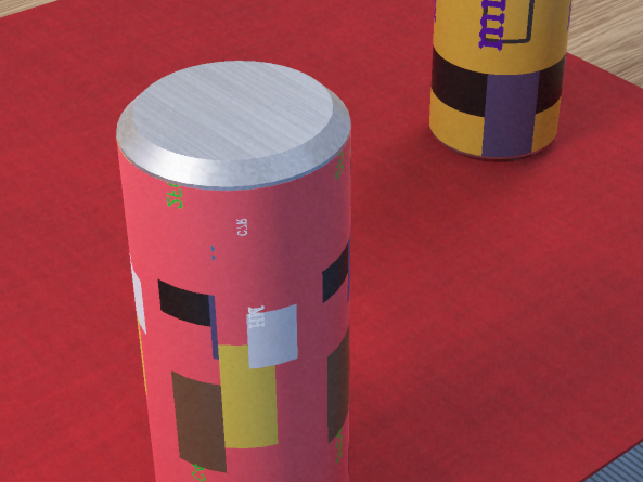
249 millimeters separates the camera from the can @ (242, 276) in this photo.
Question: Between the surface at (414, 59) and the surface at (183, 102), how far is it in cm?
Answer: 27.7

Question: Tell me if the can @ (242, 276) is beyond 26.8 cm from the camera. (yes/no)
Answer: No

